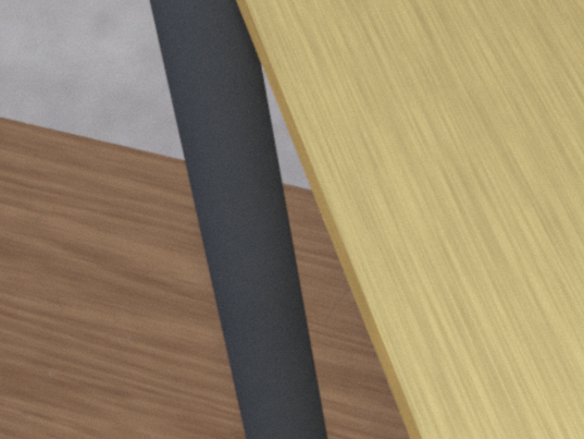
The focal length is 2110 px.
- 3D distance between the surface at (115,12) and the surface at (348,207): 221.2 cm
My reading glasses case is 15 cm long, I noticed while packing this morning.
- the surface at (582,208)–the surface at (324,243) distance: 86.5 cm
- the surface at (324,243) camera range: 116.3 cm
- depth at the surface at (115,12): 249.3 cm
